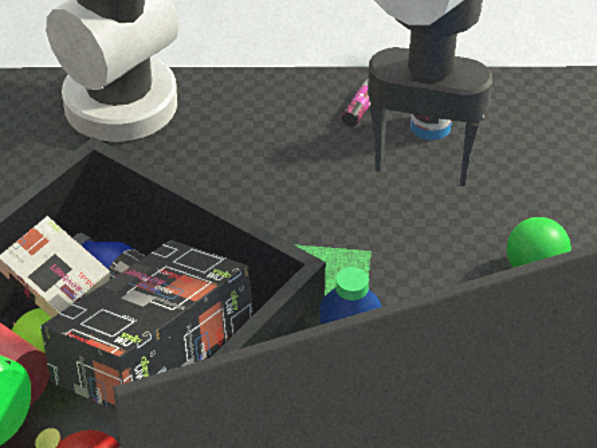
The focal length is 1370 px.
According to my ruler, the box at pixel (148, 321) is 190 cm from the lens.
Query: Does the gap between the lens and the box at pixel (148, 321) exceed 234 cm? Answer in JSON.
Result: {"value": false}
